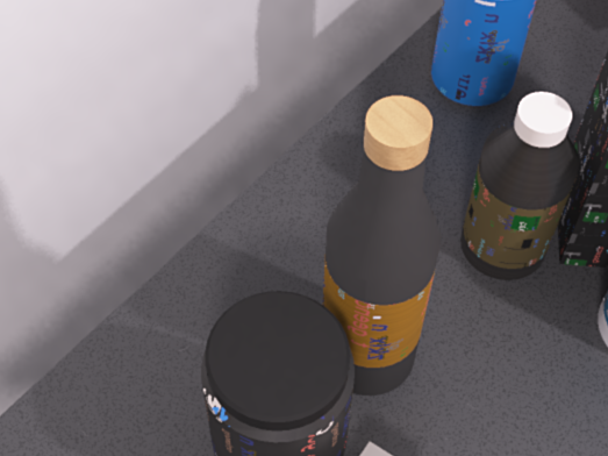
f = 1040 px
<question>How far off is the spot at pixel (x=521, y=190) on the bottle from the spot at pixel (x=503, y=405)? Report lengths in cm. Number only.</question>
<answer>13.5</answer>
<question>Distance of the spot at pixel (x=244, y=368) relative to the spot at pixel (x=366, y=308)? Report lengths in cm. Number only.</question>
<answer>7.4</answer>
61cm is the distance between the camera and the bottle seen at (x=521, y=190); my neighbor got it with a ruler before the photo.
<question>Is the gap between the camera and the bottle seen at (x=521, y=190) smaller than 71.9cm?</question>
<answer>Yes.</answer>
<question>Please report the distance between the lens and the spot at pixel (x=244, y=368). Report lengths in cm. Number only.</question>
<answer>52.8</answer>
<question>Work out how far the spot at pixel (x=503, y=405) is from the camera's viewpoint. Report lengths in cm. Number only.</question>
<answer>64.2</answer>
